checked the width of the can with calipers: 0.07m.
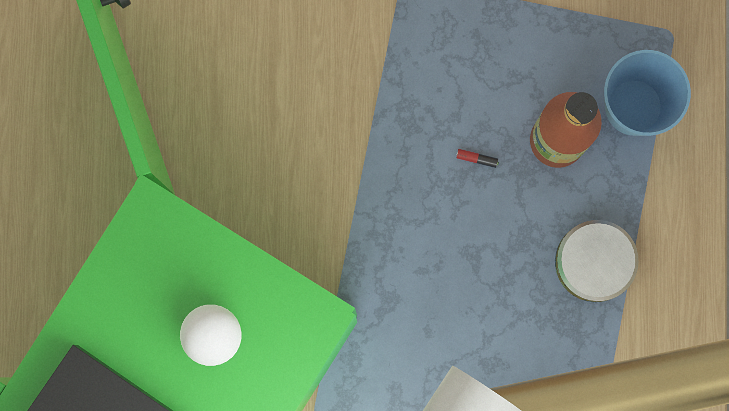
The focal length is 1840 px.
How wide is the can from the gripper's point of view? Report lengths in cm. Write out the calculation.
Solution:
True size = 7.0 cm (given)
So the width is 7.0 cm.
